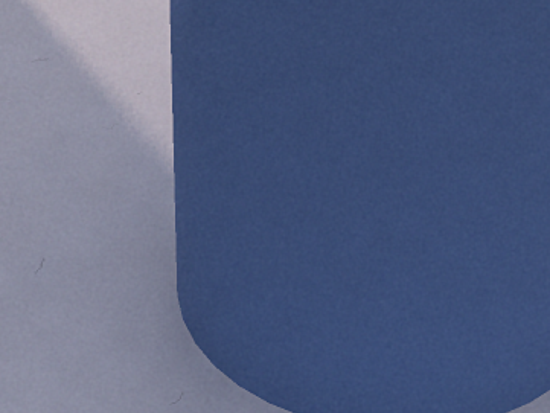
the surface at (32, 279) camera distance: 35.3 centimetres
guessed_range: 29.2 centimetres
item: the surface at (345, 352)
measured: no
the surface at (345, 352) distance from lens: 31.6 centimetres
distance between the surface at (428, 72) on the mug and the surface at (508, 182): 2.4 centimetres
